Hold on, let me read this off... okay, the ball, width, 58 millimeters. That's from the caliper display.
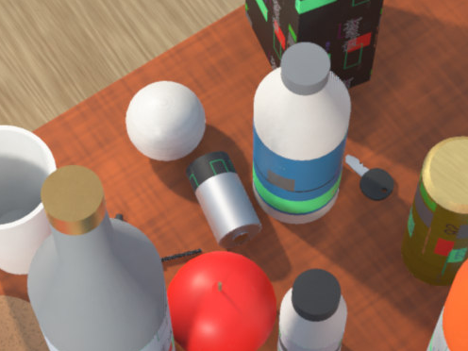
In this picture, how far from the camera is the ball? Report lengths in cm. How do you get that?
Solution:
Physical size ≈ 5.8 cm (from the question)
Opposite edges: (125, 120), (205, 120)
Size in the image = 205 - 125 = 80 px
Focal length ≈ 1380 px
Distance = focal length × physical size / size in the image = 1380 × 5.8 / 80 = 100.0 cm
